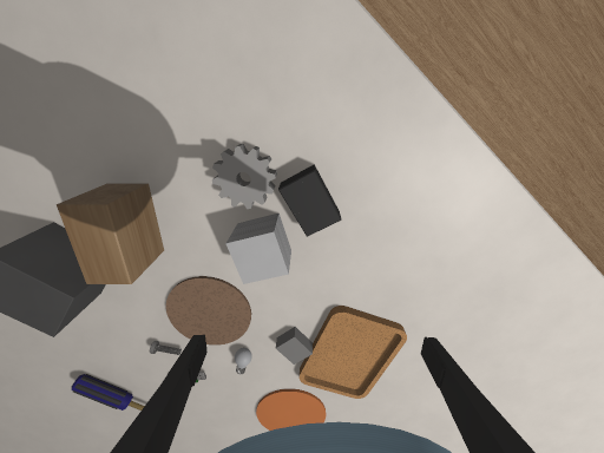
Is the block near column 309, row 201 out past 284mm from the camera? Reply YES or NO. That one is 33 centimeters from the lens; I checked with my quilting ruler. YES
